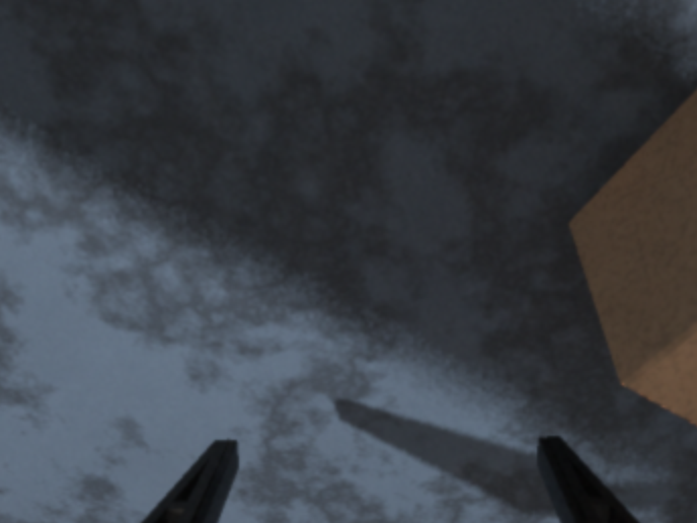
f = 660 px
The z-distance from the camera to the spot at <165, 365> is 0.184 m.
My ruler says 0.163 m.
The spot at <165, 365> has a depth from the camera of 0.163 m.
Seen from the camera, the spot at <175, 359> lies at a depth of 0.161 m.
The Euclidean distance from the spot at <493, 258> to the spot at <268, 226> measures 0.047 m.
